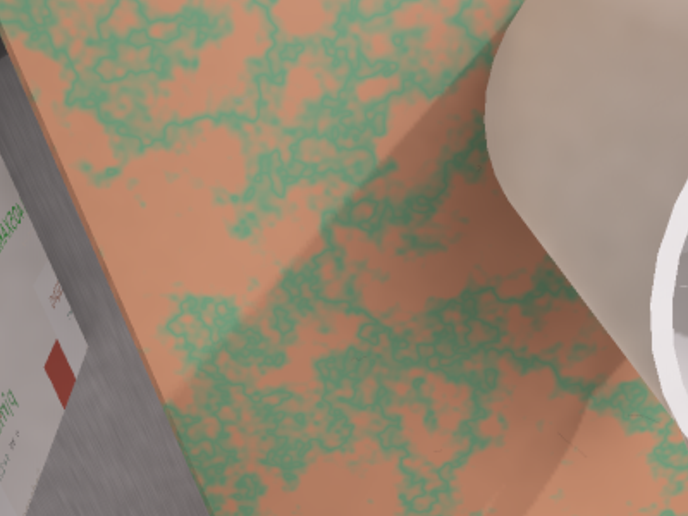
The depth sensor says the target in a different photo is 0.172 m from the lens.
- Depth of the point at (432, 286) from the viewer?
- The depth is 0.248 m.
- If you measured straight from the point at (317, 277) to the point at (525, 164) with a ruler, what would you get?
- Around 0.069 m.
